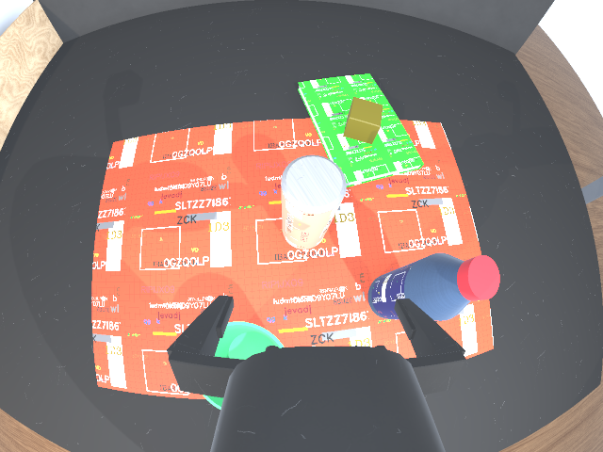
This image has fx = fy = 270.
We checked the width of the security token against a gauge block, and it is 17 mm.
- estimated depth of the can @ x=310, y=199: 207 mm
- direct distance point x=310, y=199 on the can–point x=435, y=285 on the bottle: 116 mm
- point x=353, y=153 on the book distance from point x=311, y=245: 146 mm
